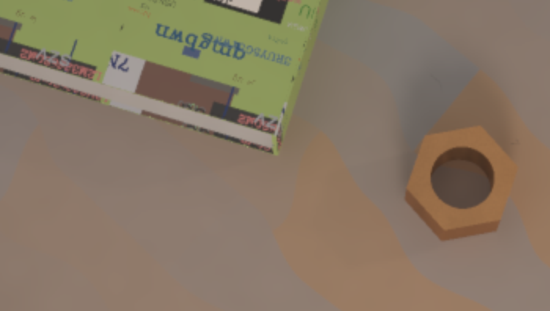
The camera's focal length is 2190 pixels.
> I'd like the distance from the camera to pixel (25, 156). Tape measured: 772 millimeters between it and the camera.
I'll go with the given 772 millimeters.
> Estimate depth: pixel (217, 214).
It's 765 millimeters away.
